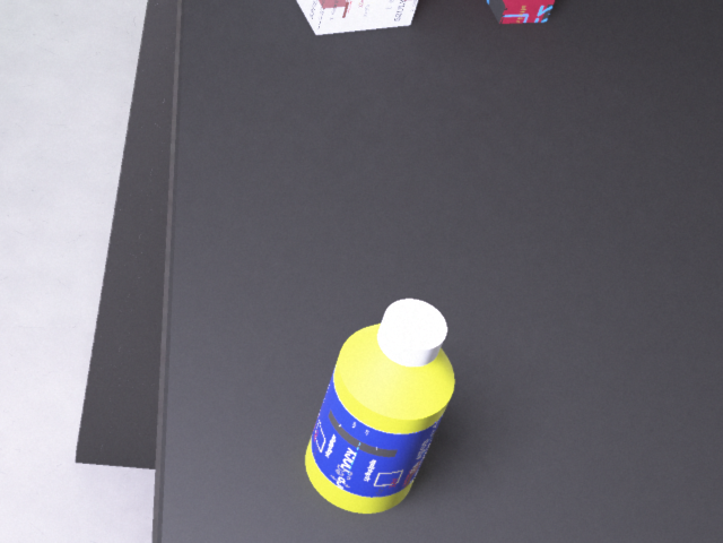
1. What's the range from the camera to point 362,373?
The depth is 738 mm.
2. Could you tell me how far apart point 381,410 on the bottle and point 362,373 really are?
Roughly 19 mm in a straight line.
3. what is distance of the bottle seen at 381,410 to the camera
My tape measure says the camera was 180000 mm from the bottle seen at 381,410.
That 180000 mm doesn't fit this picture. I'd estimate 736 mm.
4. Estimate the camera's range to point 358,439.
Its depth is about 754 mm.
